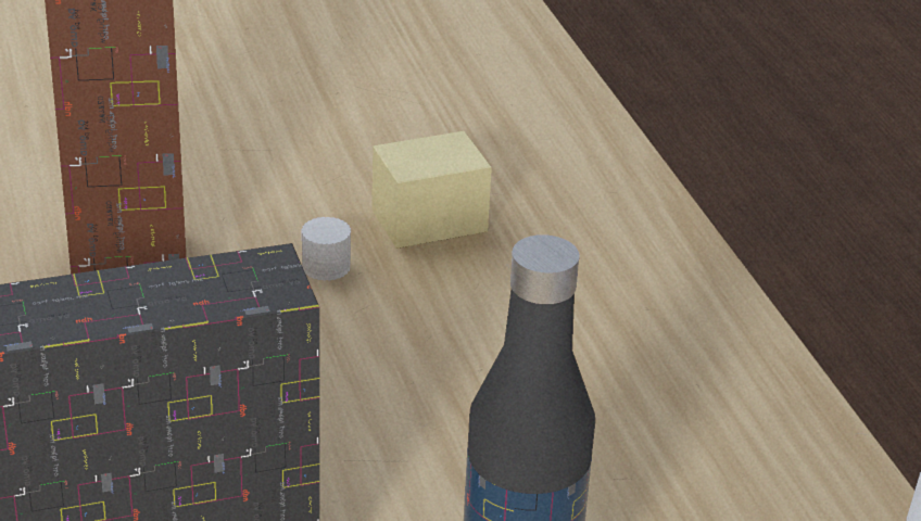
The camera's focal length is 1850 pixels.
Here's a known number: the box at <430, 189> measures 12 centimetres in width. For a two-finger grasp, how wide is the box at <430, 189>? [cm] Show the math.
Real size = 12.0 cm (given)
Answer: 12.0 cm
